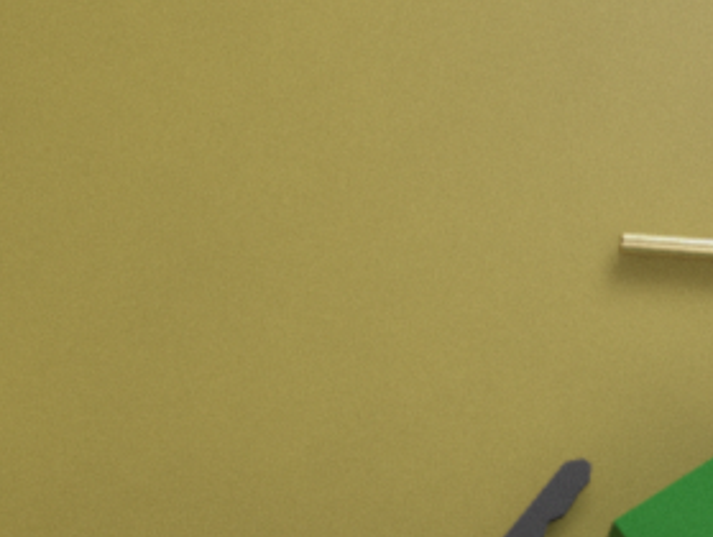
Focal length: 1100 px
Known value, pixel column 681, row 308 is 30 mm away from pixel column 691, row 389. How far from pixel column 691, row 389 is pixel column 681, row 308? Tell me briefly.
Taking depth into account, pixel column 681, row 308 and pixel column 691, row 389 are 30 mm apart.

